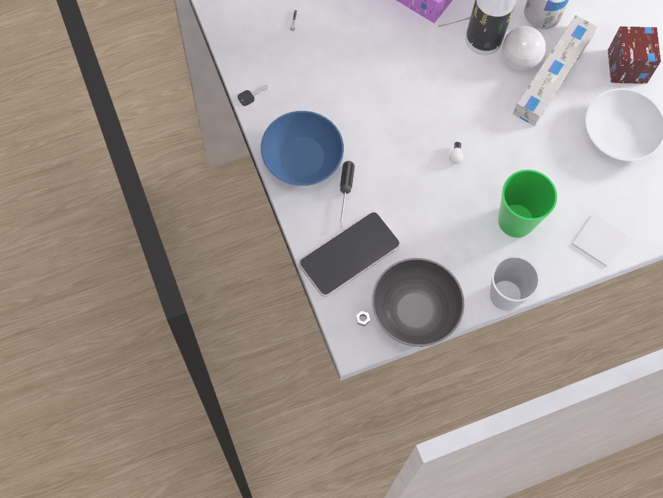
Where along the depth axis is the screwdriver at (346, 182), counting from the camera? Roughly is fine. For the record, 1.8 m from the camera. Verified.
1.8 m
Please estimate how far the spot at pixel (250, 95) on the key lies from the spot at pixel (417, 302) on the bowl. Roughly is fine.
0.5 m
